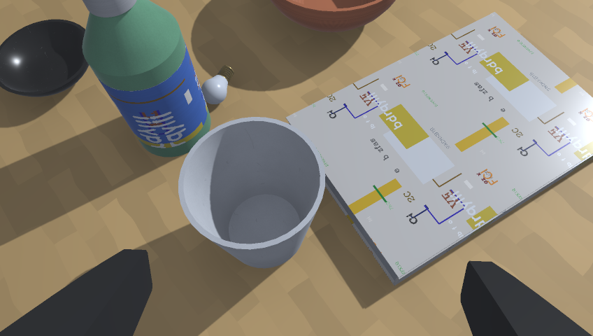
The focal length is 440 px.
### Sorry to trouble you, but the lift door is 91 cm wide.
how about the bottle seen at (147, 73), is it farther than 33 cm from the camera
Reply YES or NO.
NO

